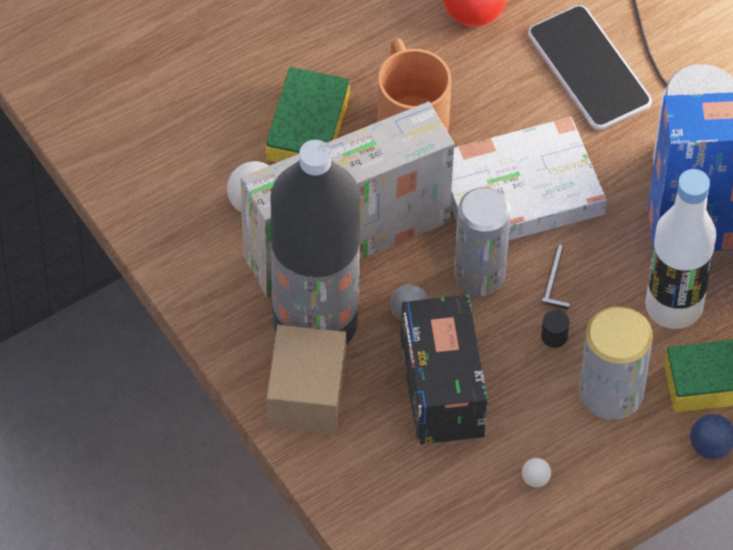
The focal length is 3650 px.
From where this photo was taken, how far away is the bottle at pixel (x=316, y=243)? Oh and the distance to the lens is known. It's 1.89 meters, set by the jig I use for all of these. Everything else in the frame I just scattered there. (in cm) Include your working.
Distance = 189.0 cm (from the question)
Answer: 189.0 cm
